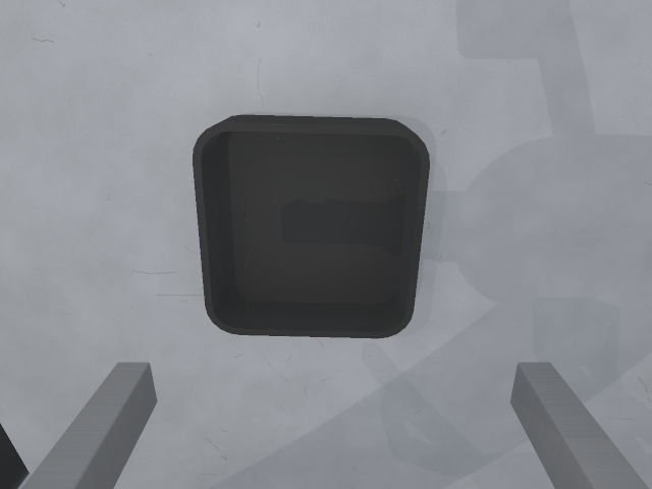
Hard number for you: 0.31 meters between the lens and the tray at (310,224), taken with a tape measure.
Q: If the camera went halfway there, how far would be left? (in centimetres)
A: 15.5 centimeters
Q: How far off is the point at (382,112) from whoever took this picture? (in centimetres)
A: 28.5 centimeters
